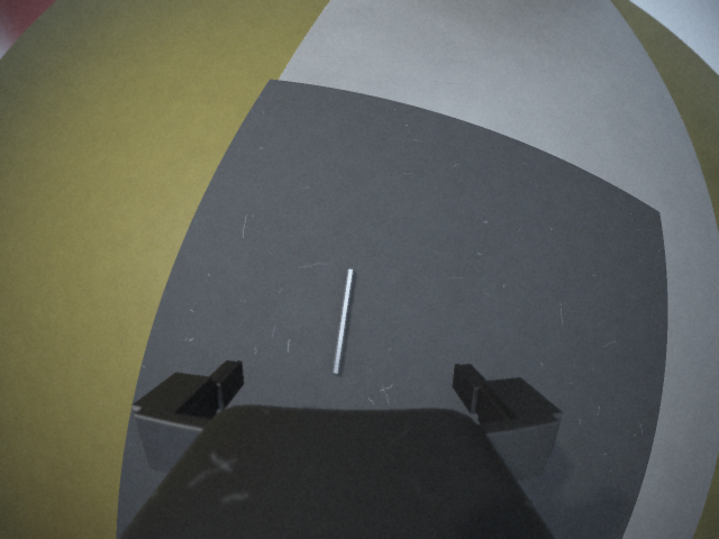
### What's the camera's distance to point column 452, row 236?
19 centimetres

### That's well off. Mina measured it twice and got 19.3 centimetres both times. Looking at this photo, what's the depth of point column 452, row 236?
19.3 centimetres

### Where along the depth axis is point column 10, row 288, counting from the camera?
73.7 centimetres

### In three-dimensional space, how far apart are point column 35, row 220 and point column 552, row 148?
160 centimetres

